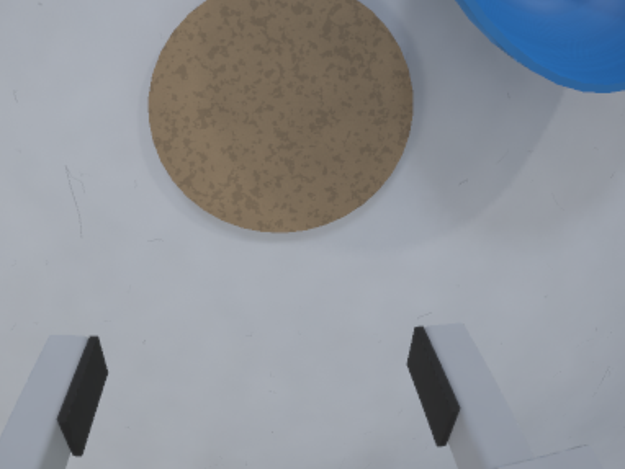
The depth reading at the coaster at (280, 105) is 7in.
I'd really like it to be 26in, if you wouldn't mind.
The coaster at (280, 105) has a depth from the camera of 7in.
